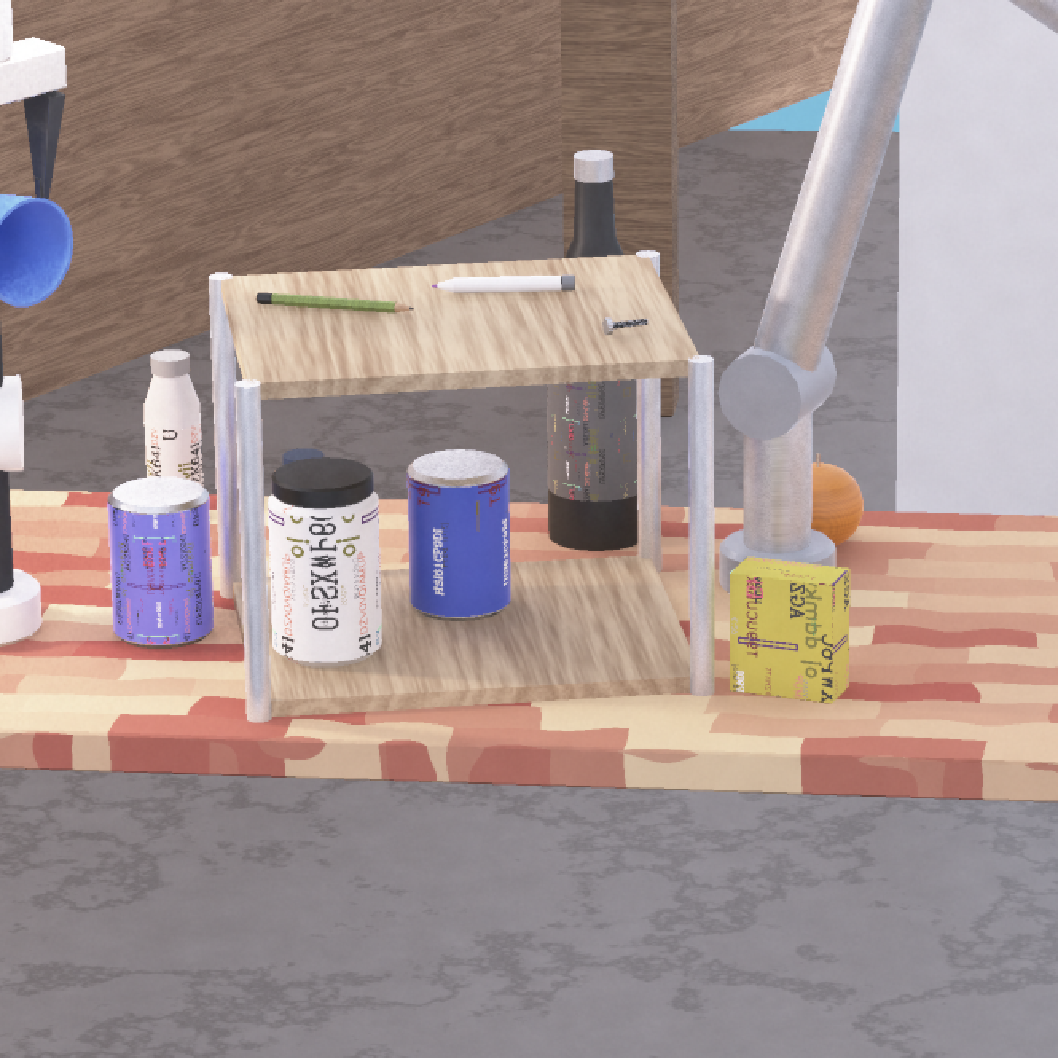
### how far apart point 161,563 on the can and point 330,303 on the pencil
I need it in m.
approx 0.23 m

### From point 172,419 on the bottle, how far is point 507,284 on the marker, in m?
Close to 0.38 m.

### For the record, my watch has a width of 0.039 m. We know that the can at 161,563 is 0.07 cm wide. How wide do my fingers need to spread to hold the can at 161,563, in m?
0.07 cm can't be right. It looks like about 0.07 m.

